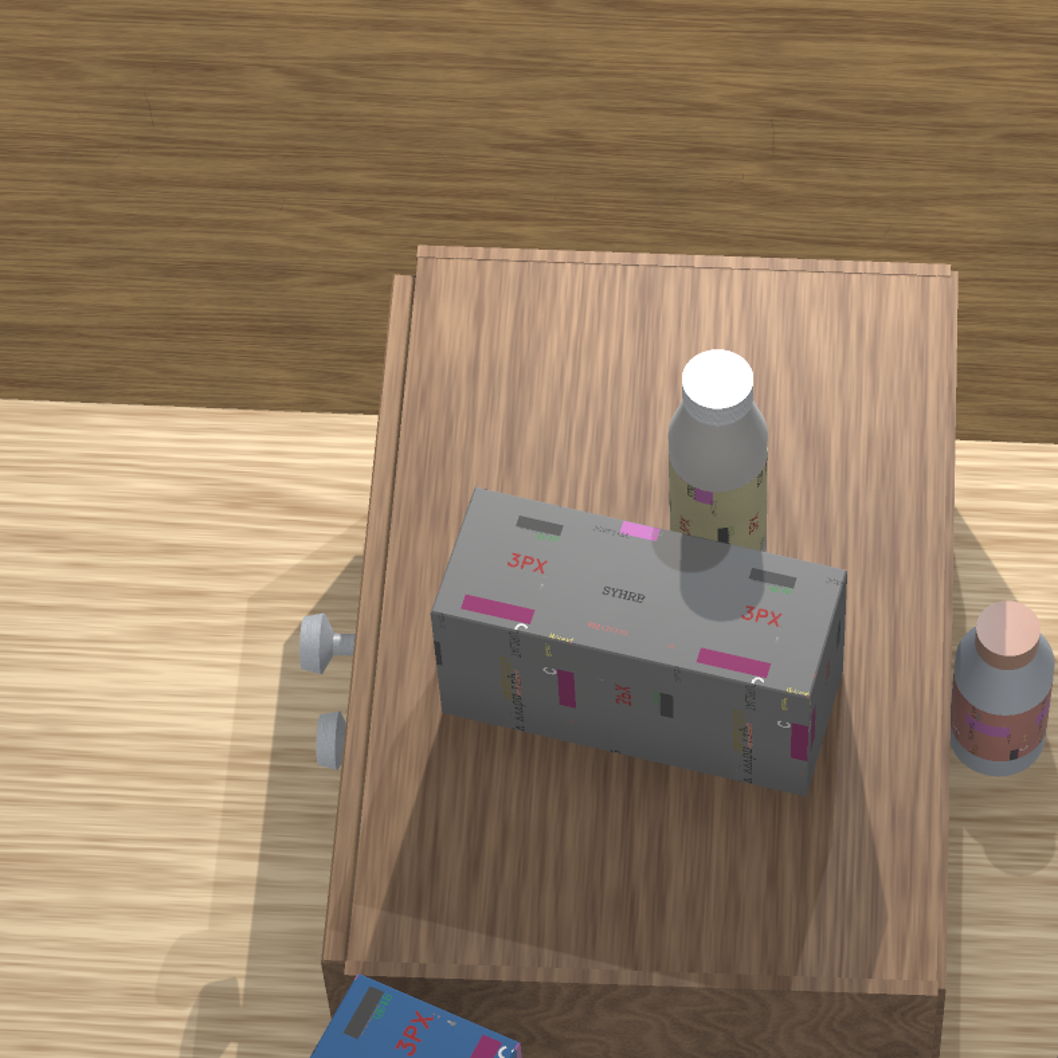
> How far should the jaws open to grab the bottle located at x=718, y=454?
0.04 metres
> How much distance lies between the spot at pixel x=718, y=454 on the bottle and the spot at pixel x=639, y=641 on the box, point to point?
0.09 metres
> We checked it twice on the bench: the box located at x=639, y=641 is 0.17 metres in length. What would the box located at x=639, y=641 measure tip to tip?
0.17 metres
